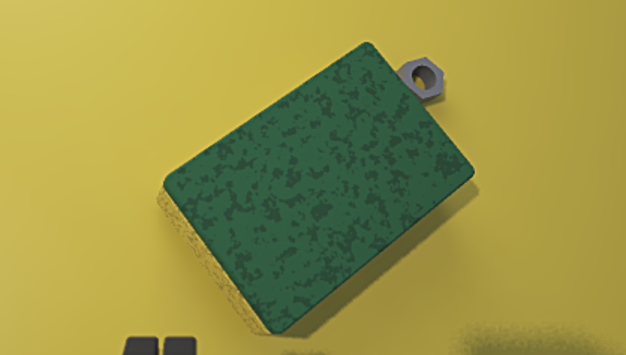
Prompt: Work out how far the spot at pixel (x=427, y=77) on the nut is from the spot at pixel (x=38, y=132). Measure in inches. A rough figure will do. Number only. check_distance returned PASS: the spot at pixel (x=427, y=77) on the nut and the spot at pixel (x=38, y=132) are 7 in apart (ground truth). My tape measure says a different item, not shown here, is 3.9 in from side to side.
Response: 7

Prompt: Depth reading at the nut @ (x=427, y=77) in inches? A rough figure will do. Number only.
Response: 11

